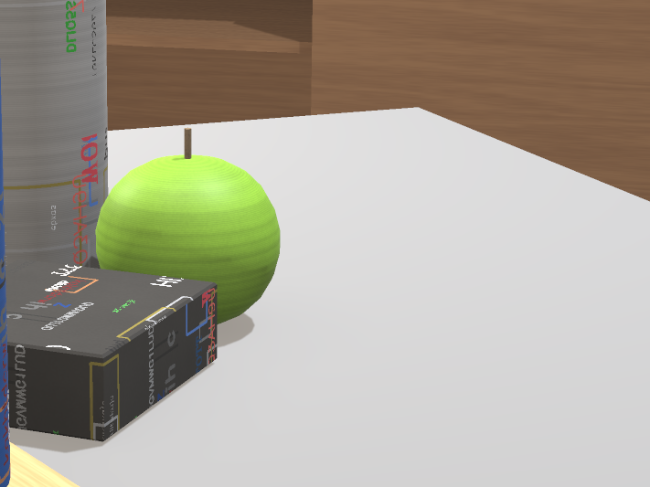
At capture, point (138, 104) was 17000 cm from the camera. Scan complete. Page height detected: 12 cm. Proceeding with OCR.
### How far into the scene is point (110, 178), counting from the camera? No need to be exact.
92 cm

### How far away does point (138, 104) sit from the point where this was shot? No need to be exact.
It looks closer to 217 cm, so I'd double-check that 17000 cm.

